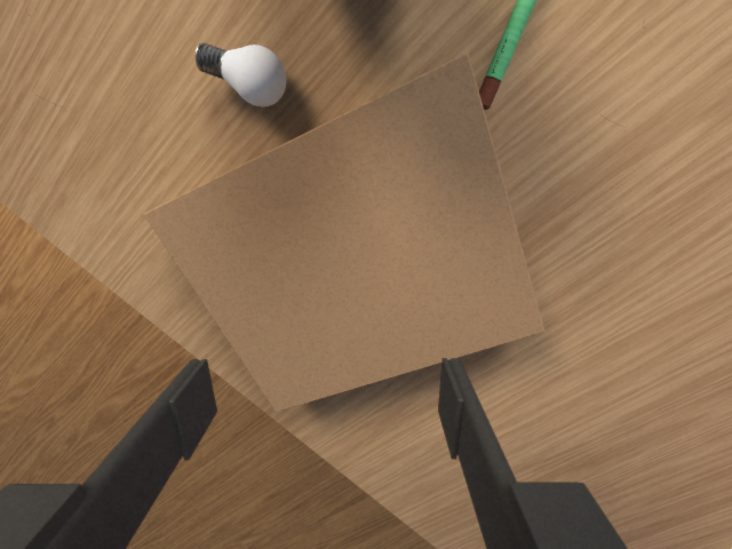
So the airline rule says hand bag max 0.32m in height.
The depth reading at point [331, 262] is 0.19m.
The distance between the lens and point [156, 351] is 1.39m.
